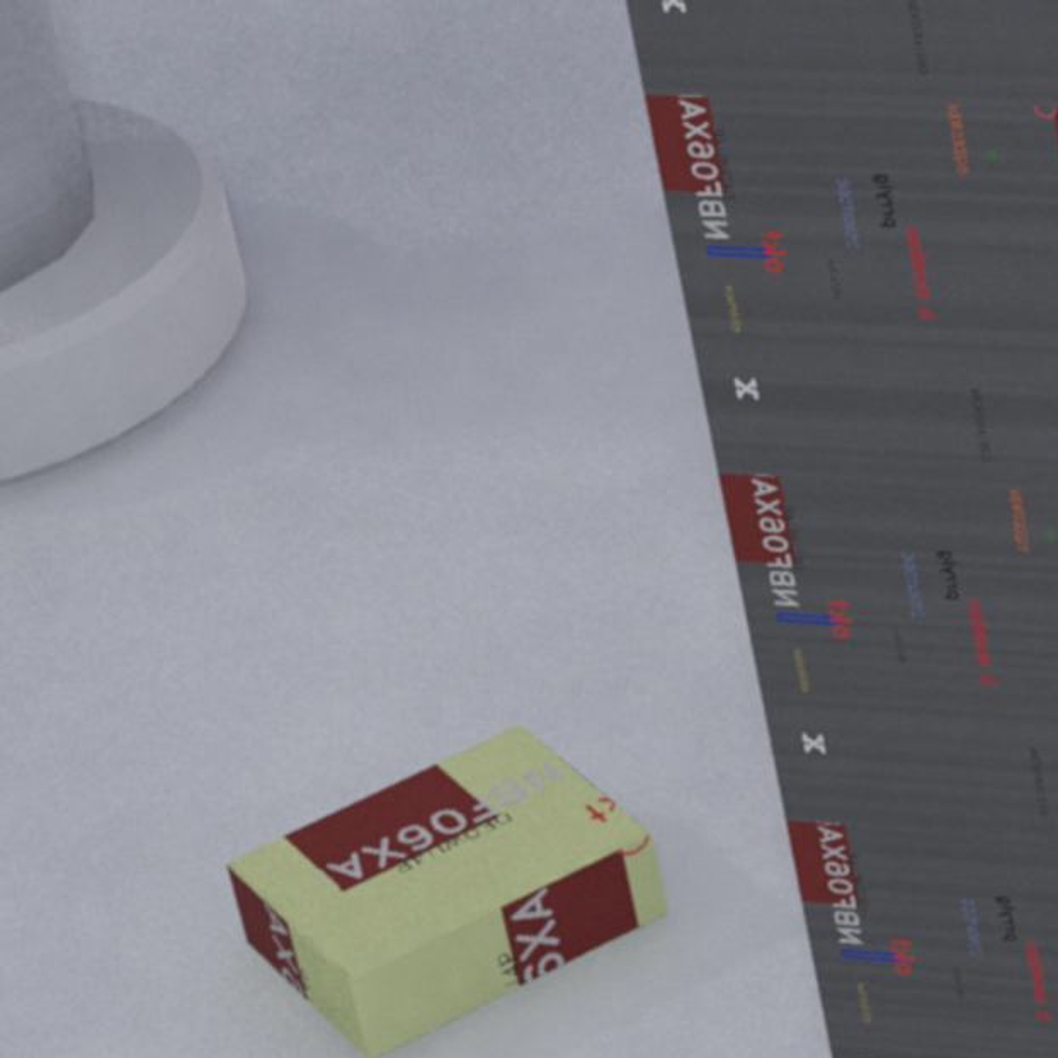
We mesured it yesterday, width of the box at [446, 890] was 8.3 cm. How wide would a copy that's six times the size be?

That comes to 49.8 cm.

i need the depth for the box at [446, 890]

That's 120.8 cm.

